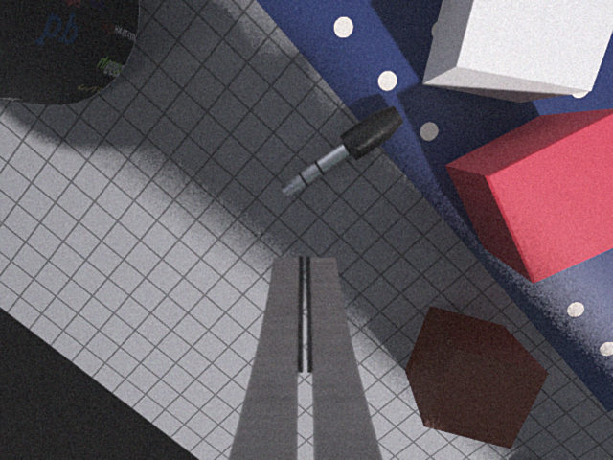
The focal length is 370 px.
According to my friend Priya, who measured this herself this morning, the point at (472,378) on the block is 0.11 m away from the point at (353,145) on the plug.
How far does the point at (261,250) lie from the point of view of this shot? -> About 0.187 m
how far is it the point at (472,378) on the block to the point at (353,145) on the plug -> 0.11 m
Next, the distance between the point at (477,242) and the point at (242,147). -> About 0.122 m
